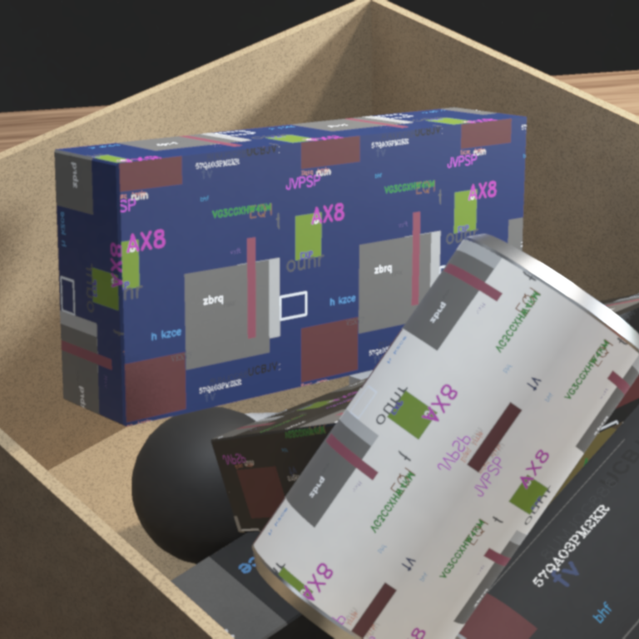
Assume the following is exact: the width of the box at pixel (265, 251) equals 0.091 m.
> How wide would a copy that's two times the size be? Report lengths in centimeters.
18.2 cm
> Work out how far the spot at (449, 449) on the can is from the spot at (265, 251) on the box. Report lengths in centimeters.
Around 11.5 cm
